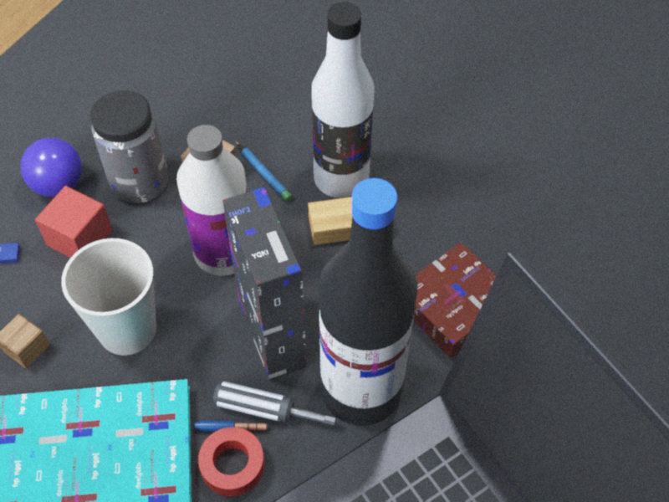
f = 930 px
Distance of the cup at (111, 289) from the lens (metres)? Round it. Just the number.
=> 0.89
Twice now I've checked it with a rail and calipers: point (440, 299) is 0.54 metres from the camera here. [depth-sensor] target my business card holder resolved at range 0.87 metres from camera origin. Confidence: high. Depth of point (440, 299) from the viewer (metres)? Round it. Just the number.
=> 0.54
